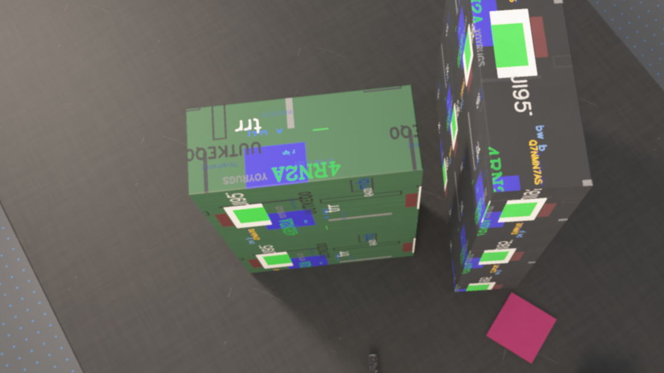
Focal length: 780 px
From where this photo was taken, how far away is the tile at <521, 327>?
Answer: about 27.8 in
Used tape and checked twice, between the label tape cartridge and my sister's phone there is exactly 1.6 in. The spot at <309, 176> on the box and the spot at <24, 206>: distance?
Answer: about 15.4 in
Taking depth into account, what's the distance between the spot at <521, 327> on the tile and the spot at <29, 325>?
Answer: about 39.9 in
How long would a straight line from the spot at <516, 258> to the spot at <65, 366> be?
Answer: about 40.4 in
